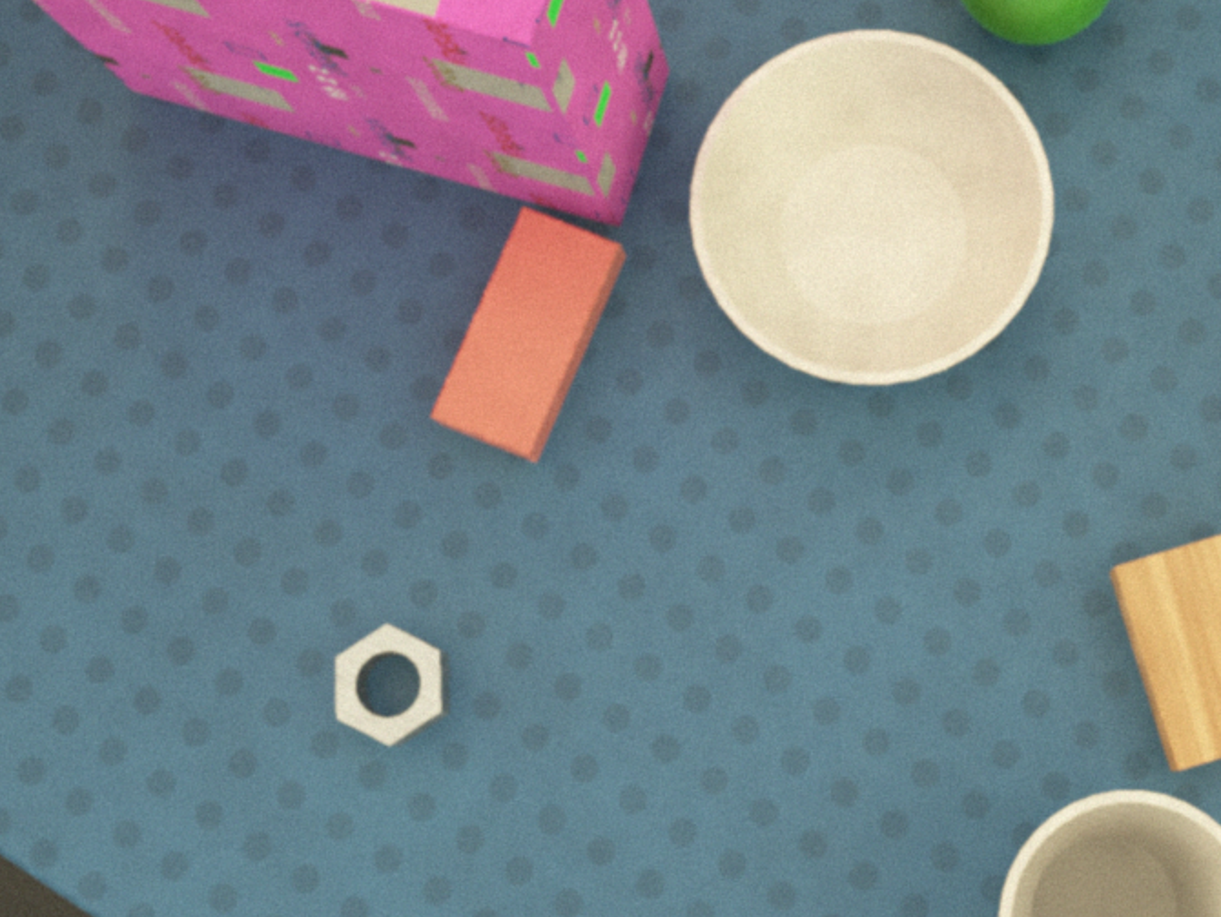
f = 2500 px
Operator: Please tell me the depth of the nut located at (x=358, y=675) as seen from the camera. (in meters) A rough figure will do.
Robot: about 0.78m
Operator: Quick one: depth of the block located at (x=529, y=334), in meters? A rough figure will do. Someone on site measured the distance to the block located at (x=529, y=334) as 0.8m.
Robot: 0.8m
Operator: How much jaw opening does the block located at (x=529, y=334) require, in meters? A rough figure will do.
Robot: about 0.04m
